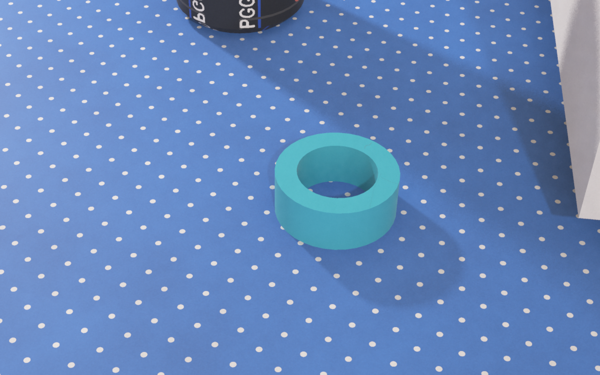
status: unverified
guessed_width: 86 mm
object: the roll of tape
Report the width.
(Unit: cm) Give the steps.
Depth ≈ 38.2 cm
Opposite edges: (274, 191), (398, 191)
Span in the image = 398 - 274 = 124 px
Focal length ≈ 990 px
Real span = depth · span in the image / focal length = 38.2 · 124 / 990 = 4.8 cm
